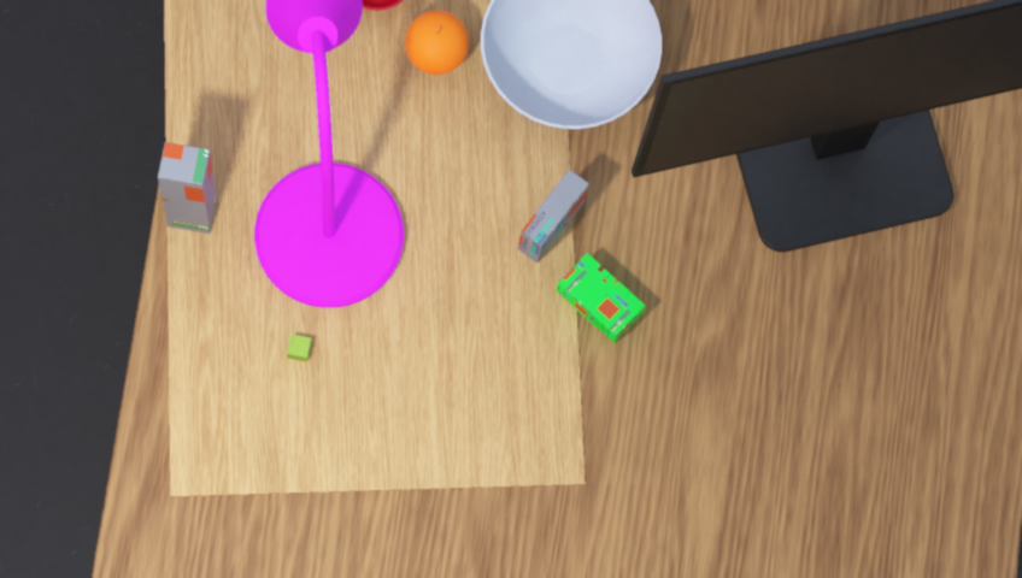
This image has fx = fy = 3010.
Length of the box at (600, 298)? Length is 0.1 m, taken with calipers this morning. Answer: 0.1 m
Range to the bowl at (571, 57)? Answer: 3.89 m
